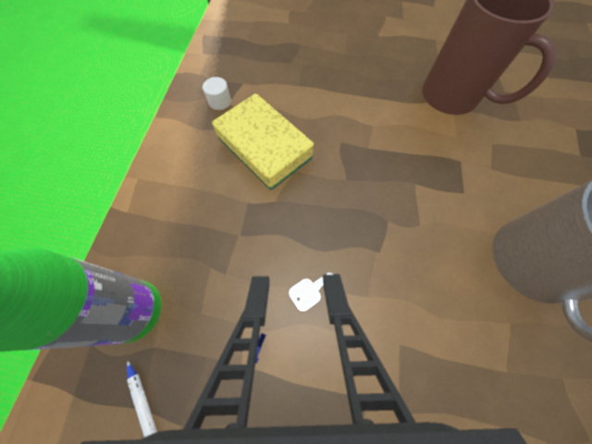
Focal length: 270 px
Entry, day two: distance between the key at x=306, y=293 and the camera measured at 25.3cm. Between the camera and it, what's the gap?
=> 25.3cm
